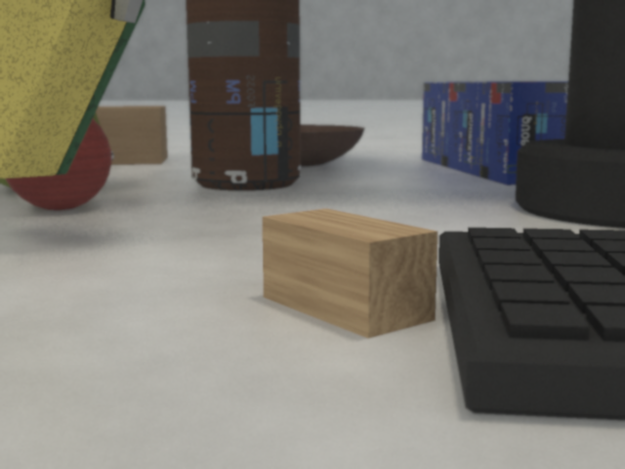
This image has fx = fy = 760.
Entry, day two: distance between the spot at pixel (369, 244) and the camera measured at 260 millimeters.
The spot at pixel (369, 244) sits 260 millimeters from the camera.
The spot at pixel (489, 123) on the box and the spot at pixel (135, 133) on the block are 390 millimeters apart.
